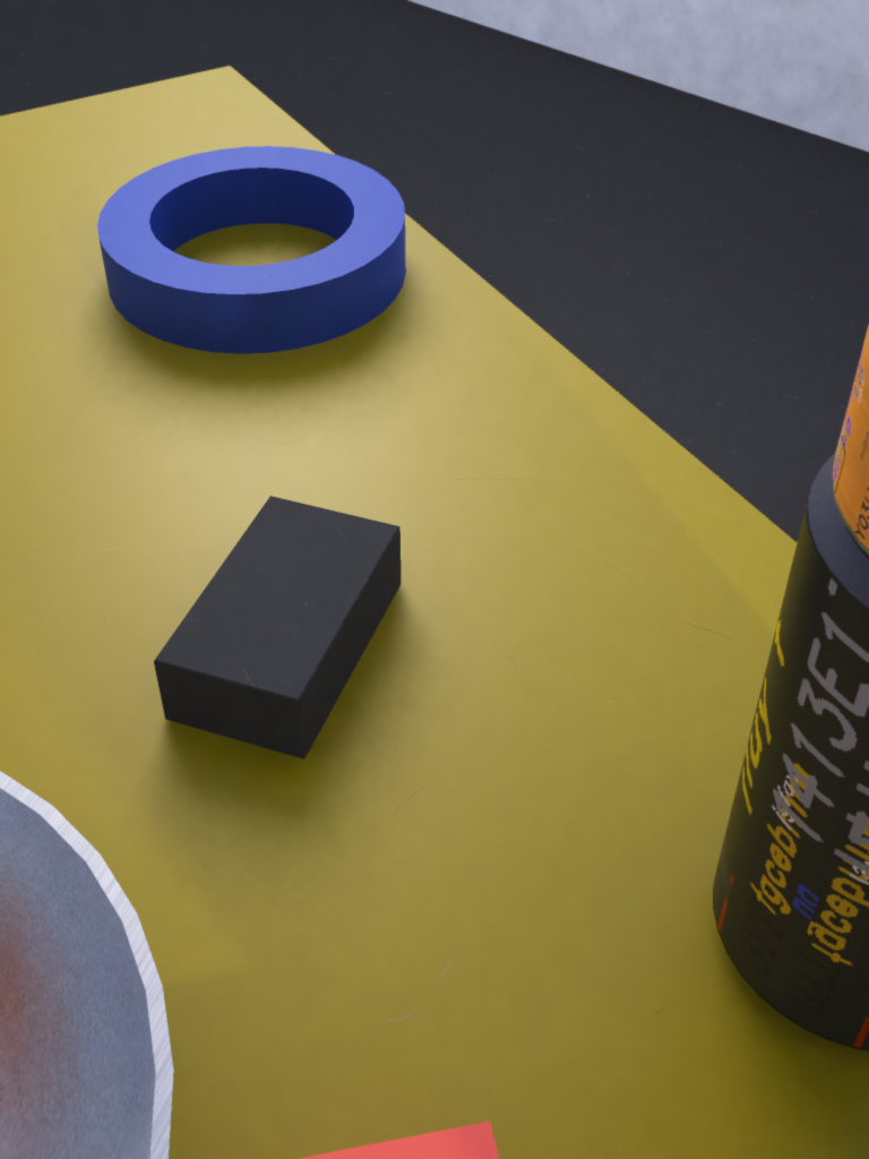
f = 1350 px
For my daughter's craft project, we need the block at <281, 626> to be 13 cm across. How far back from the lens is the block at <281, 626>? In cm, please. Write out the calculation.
Physical size ≈ 4.4 cm
Endpoints: (210, 582), (356, 663)
Size in the image = √((356 − 210)² + (663 − 582)²) = 167 px
Distance from the camera = focal length × physical size / size in the image = 1350 × 4.4 / 167 = 35.6 cm
